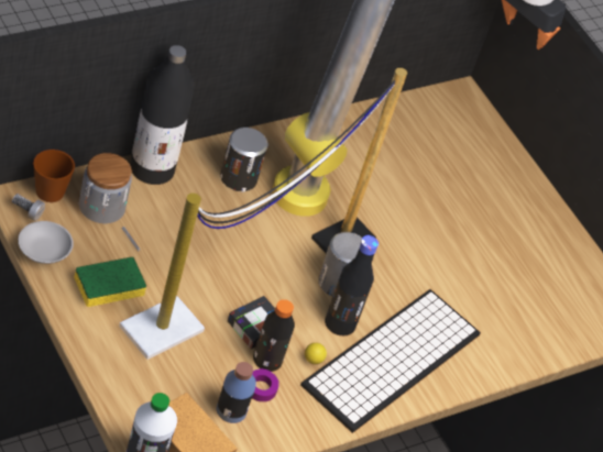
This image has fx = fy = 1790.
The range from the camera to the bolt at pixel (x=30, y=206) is 327 cm.
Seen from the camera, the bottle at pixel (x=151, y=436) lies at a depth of 289 cm.
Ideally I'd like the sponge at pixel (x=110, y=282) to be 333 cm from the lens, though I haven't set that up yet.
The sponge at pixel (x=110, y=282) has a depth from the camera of 319 cm.
